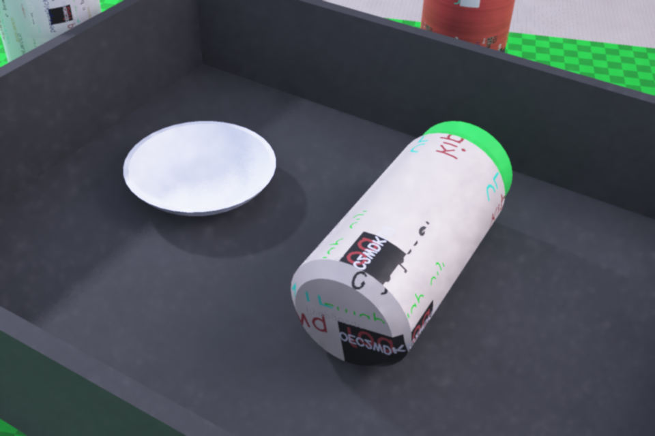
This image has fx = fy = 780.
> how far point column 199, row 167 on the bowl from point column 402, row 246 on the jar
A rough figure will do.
About 18cm
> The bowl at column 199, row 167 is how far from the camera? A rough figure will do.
About 47cm
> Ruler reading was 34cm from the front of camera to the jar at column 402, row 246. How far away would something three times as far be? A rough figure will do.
102cm
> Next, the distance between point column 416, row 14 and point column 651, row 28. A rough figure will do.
About 60cm
